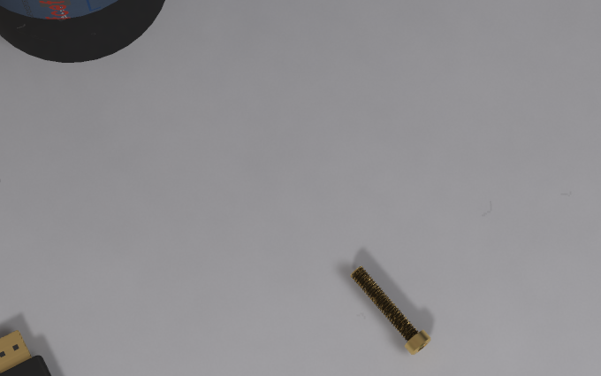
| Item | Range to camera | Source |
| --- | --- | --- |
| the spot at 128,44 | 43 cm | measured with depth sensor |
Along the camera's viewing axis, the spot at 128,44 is 43 cm out.
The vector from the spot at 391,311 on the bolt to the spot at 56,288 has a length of 9.5 cm.
